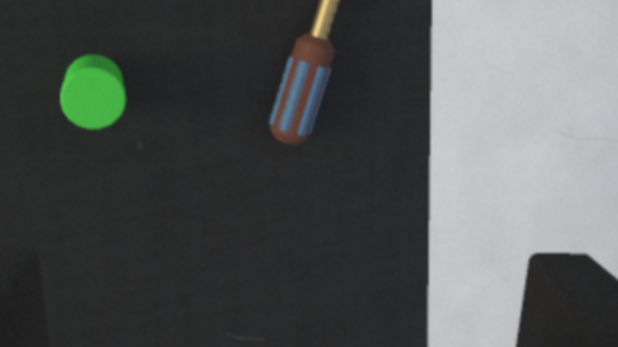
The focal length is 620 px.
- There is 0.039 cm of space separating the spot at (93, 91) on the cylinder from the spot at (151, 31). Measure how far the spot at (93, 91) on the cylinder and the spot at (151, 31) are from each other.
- I think there's been a mix-up: it looks like 0.039 metres, not 0.039 cm.
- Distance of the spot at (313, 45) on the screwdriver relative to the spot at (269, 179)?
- ~0.06 metres
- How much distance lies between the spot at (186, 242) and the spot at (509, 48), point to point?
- ~0.16 metres
